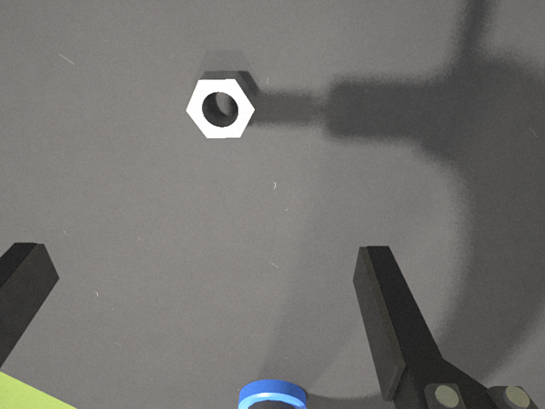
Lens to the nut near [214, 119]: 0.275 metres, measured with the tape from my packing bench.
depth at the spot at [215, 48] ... 0.257 metres
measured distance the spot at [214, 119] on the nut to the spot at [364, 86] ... 0.116 metres
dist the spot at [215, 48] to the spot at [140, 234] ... 0.2 metres
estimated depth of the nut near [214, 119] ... 0.275 metres
